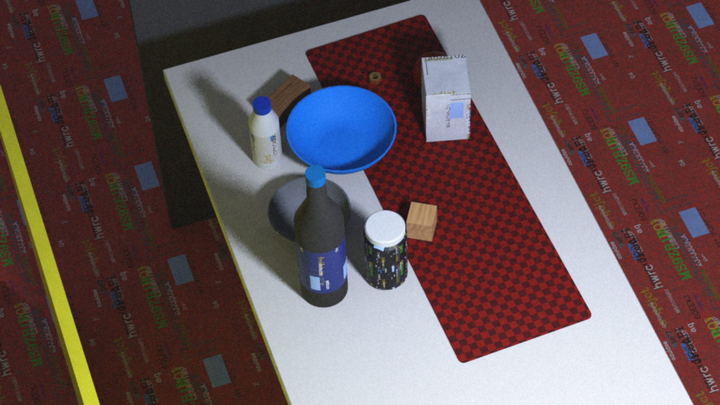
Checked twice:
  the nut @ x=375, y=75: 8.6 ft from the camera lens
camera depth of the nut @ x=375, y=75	8.6 ft
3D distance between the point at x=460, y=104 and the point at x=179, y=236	2.7 ft
